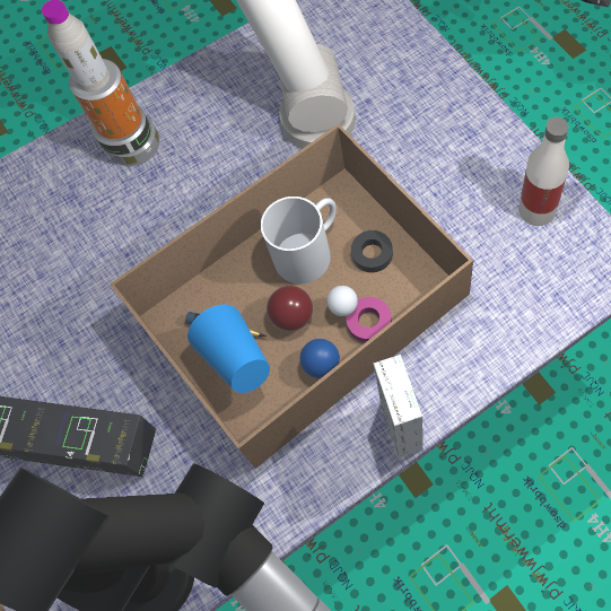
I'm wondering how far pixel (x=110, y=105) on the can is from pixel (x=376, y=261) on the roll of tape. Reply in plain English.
They're about 0.45 m apart.

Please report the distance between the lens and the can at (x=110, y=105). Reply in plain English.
Depth: 1.26 m.

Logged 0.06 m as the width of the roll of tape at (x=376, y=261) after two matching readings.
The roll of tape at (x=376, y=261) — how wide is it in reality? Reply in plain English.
0.06 m wide.

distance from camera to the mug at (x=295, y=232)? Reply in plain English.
The camera is 1.29 m from the mug at (x=295, y=232).

